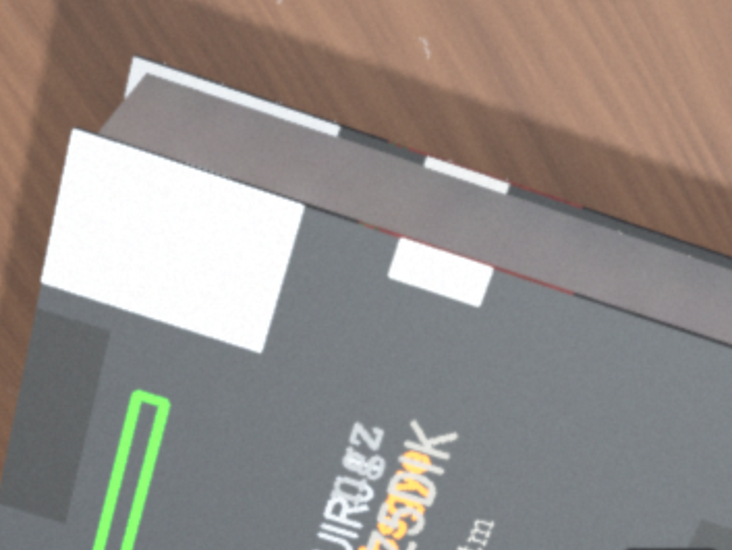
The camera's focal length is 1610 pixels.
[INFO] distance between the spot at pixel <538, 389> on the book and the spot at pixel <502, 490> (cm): 1.6
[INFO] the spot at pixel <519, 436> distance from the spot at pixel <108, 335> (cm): 5.3
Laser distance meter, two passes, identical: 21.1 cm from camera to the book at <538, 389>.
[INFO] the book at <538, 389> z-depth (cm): 21.1
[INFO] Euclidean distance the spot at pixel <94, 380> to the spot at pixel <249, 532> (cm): 3.1
